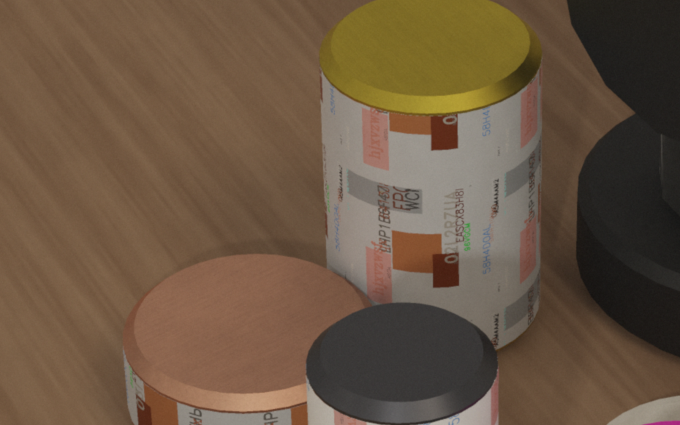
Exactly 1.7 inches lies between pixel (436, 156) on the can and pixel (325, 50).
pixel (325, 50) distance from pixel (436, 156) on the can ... 1.7 inches
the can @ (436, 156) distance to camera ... 32 inches
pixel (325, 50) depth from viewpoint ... 32.6 inches
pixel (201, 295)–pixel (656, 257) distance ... 4.8 inches
